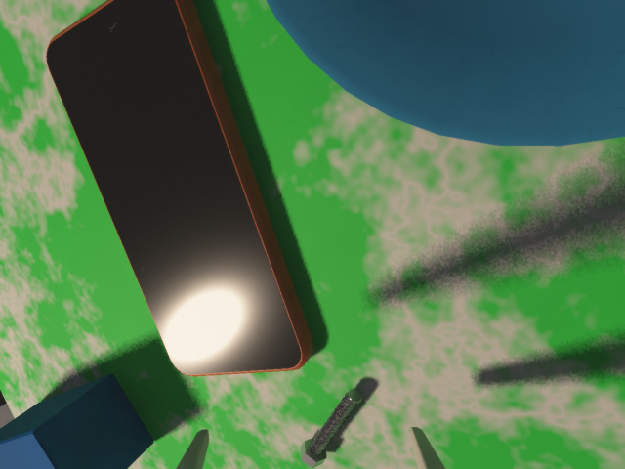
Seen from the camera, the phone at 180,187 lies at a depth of 16.7cm.
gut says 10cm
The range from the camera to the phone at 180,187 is 16.7cm.
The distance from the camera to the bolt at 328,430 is 17.6cm.
